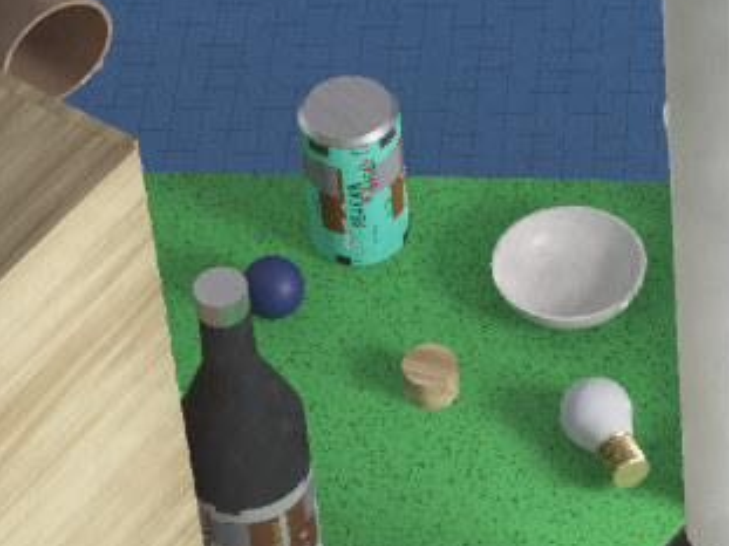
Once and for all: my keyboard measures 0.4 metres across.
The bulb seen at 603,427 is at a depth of 2.24 metres.
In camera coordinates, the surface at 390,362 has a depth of 2.34 metres.
